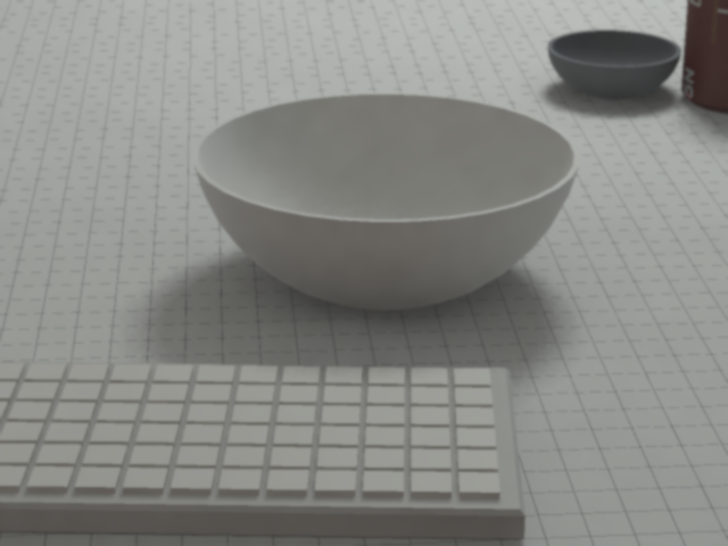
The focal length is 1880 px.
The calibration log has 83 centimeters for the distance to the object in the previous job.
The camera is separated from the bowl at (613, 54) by 130.5 centimeters.
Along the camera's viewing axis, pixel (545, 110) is 123.7 centimeters out.
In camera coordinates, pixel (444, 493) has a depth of 74 centimeters.
